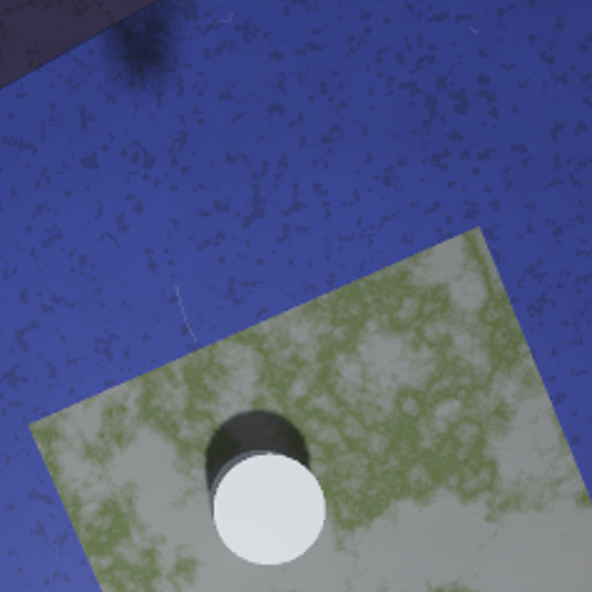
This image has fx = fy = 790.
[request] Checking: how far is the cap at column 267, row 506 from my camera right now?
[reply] 37.6 cm.
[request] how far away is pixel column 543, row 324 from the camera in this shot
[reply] 44.2 cm.
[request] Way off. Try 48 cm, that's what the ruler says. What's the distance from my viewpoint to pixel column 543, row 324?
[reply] 48 cm.
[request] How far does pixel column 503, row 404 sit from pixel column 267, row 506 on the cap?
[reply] 15.1 cm.
